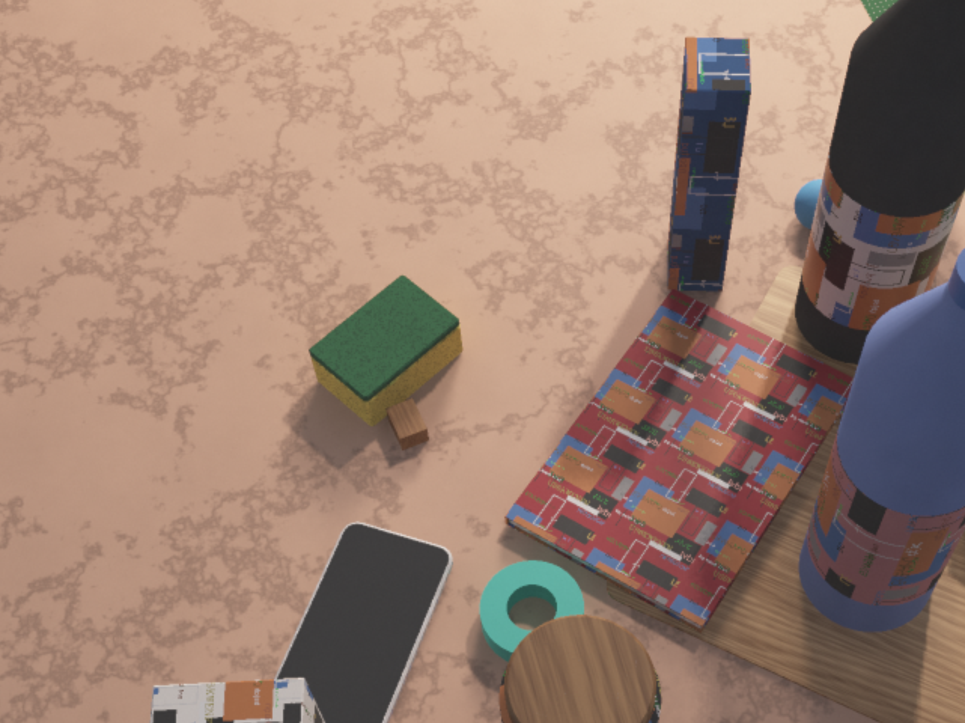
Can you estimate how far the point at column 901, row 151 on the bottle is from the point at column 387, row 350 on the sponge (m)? I get 0.359 metres.
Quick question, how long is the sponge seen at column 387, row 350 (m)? About 0.096 metres.
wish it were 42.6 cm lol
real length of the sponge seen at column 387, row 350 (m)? 0.096 metres.
